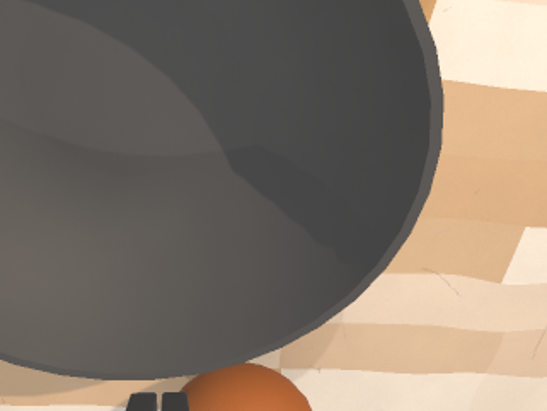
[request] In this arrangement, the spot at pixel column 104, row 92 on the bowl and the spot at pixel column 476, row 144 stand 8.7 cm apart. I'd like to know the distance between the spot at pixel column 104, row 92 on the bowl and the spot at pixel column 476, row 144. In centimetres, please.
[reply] I get 8.7 cm.
